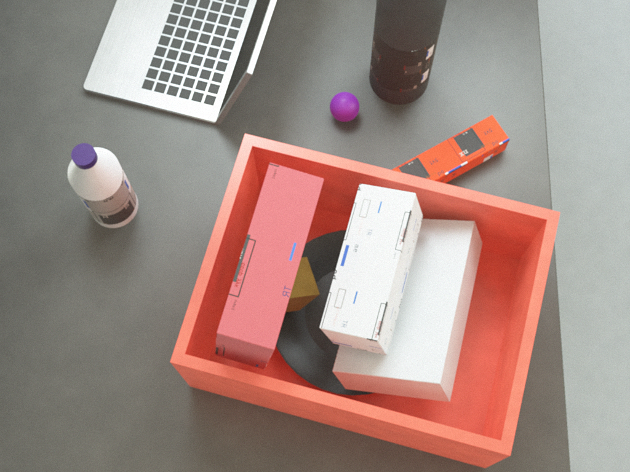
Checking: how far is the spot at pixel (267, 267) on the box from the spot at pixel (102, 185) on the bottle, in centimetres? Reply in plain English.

Straight line: 28.9 centimetres.

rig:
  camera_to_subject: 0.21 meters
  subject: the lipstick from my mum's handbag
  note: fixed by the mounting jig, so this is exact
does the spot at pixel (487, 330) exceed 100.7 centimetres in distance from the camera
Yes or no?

Yes

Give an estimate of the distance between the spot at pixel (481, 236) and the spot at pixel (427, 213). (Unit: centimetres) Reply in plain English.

It comes to 8.4 centimetres.

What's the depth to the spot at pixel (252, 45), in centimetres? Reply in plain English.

Roughly 121.5 centimetres from the viewpoint.

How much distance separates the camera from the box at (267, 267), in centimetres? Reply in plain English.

Approximately 102.4 centimetres.

